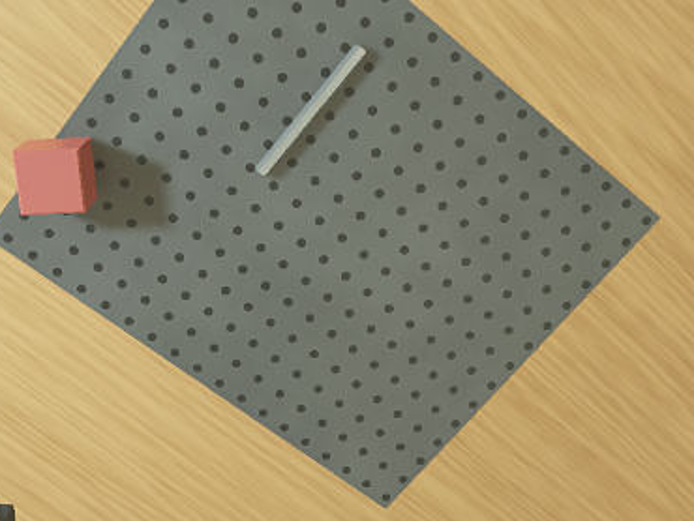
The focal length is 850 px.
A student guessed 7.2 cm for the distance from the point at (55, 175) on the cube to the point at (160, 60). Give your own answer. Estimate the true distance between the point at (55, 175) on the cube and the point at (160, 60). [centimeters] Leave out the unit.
7
